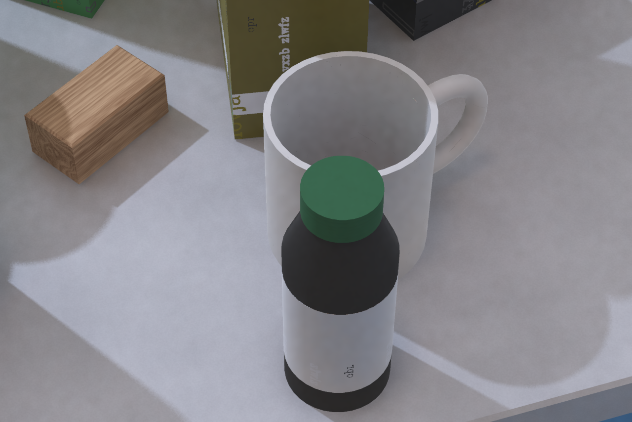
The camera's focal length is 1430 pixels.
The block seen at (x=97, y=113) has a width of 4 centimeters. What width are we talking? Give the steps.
Actual size = 4.0 cm (given)
No estimate is needed, so the answer is 4.0 cm.
